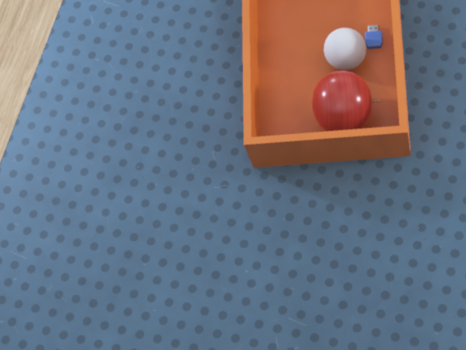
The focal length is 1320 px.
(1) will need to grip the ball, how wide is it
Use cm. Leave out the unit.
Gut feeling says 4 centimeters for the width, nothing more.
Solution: 5
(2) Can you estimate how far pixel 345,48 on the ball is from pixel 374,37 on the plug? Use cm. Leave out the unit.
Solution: 6
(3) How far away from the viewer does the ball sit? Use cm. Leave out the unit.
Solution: 168
